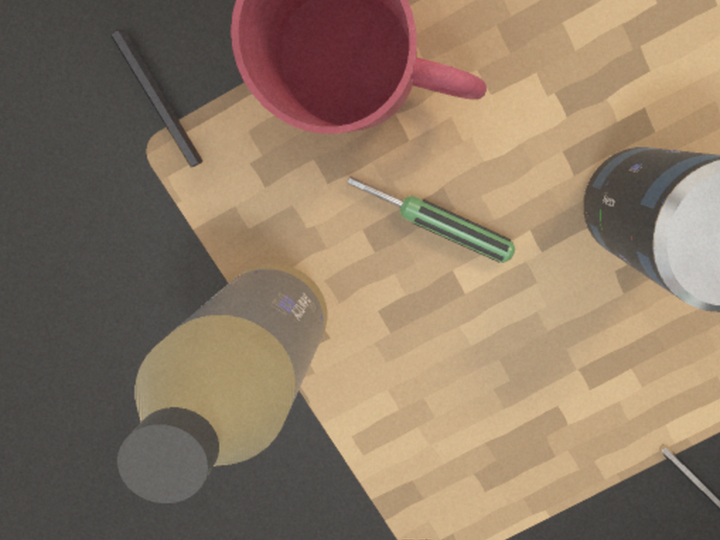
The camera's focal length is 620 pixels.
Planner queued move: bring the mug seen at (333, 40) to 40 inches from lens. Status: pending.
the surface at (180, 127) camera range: 14 inches
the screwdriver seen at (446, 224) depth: 14 inches
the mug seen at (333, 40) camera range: 14 inches
